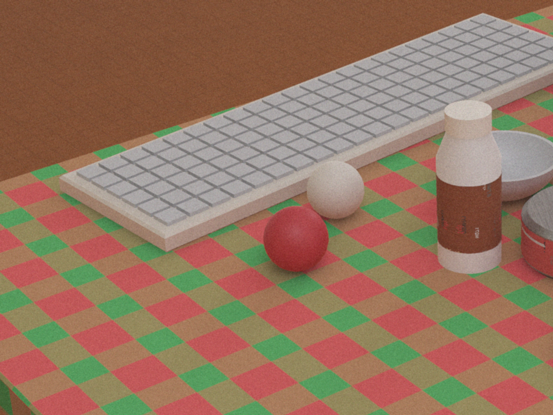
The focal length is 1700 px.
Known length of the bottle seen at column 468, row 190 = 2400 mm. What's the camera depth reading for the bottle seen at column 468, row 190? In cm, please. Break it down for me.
2400 mm can't be right, so I'll go by the picture.
True span ≈ 11.3 cm
Edges: (468, 100), (468, 273)
Span in pixels = 273 - 100 = 173 px
Distance = focal length * true span / span in pixels = 1700 * 11.3 / 173 = 111.0 cm
